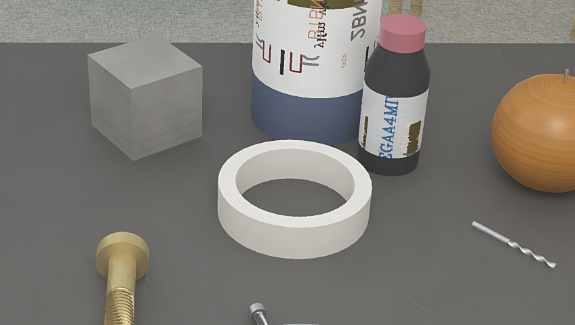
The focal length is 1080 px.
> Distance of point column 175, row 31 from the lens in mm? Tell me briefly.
2449 millimeters or so.
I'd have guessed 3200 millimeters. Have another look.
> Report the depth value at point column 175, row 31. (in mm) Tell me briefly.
Maybe 2449 millimeters.
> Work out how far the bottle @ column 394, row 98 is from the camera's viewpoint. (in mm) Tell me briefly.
The bottle @ column 394, row 98 sits about 700 millimeters away.
